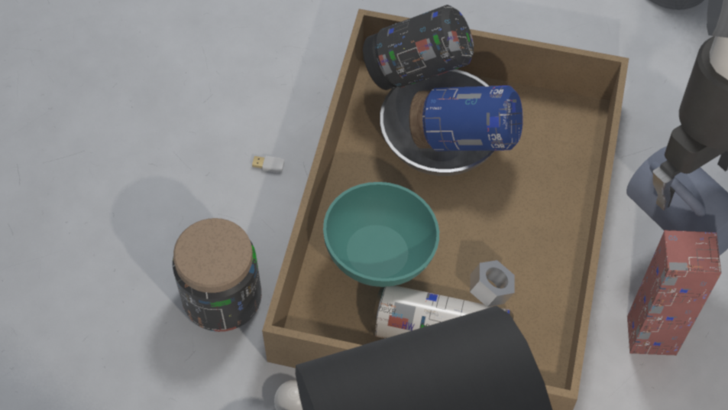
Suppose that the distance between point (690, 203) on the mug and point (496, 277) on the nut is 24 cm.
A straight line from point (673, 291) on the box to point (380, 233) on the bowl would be 35 cm long.
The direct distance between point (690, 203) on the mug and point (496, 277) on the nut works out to 24 cm.
